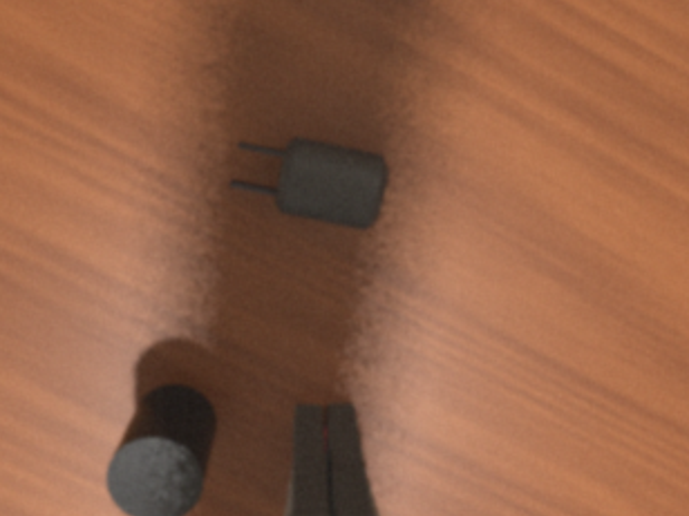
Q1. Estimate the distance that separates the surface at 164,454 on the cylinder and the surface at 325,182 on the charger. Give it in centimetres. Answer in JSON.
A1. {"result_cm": 9.9}

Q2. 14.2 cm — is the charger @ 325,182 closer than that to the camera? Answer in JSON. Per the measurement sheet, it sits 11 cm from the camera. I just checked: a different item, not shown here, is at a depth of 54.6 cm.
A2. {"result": true}

